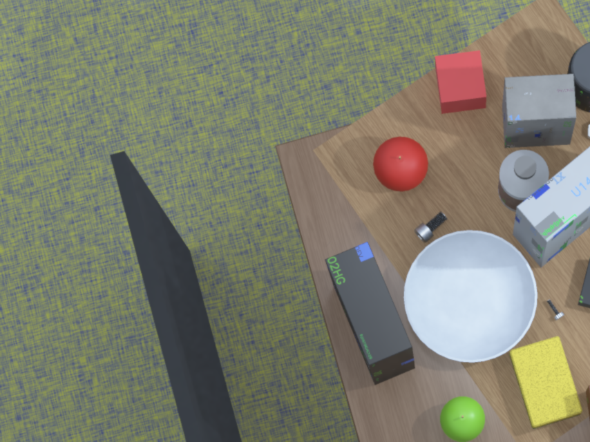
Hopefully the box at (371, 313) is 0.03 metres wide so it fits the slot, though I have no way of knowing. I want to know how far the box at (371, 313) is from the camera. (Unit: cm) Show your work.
Actual size ≈ 6.2 cm
Edge pixels: (349, 322), (394, 303)
Apparent size = √((394 − 349)² + (322 − 303)²) = 49 px
Focal length ≈ 2290 px
Depth = focal length × actual size ÷ apparent size = 2290 × 6.2 ÷ 49 = 289.8 cm
